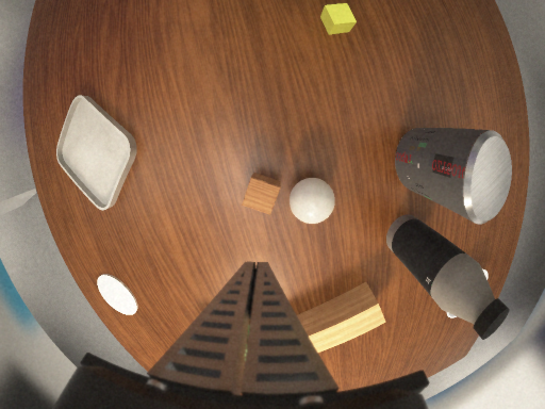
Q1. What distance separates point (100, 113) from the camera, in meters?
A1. 0.177m

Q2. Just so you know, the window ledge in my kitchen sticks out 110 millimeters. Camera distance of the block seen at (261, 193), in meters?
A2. 0.189m

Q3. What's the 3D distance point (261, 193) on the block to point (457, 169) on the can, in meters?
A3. 0.162m

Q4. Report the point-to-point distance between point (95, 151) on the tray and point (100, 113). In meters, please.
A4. 0.052m

